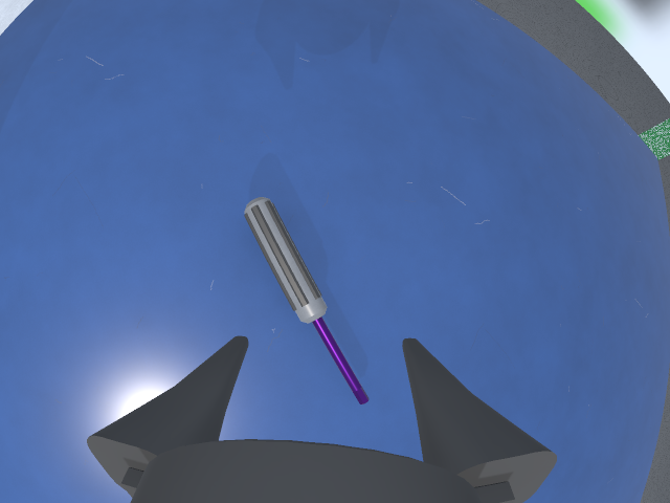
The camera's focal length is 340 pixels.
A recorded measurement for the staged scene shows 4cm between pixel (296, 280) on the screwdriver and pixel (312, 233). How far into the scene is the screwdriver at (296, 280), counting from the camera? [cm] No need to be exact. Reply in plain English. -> Relative to the camera, the screwdriver at (296, 280) sits at a depth of 19cm.
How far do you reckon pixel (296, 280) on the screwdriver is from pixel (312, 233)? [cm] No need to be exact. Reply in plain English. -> Straight-line distance, pixel (296, 280) on the screwdriver to pixel (312, 233): 4cm.
